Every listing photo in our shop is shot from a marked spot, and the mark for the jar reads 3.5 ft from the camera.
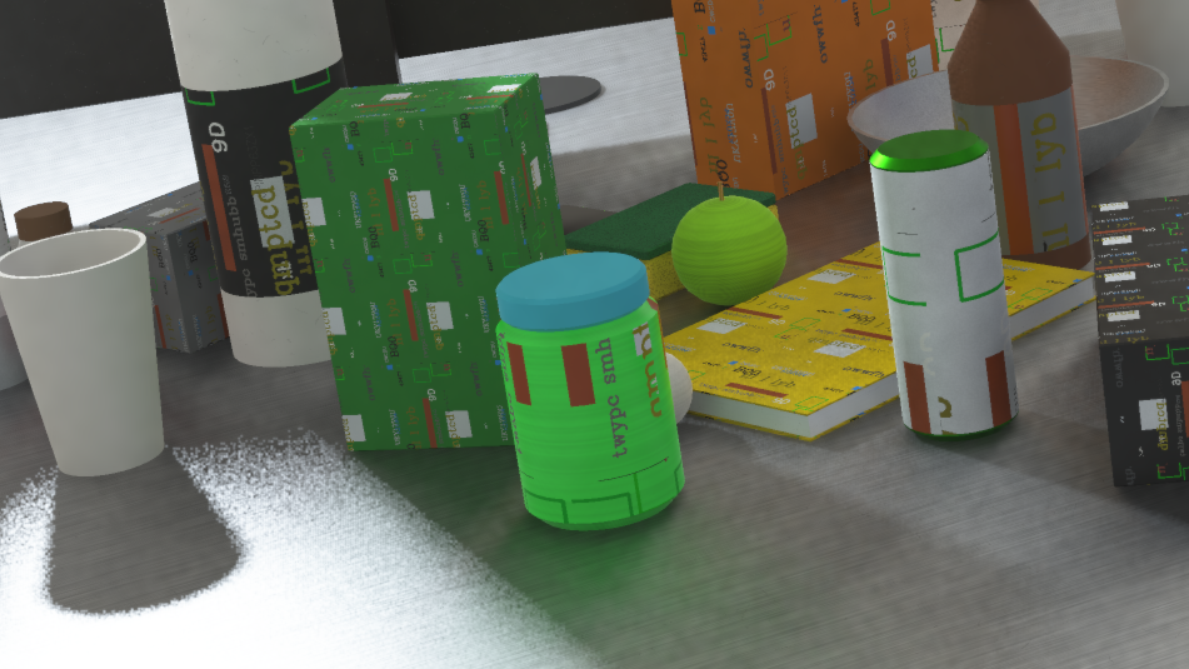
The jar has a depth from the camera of 3.5 ft.
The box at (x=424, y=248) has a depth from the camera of 3.8 ft.
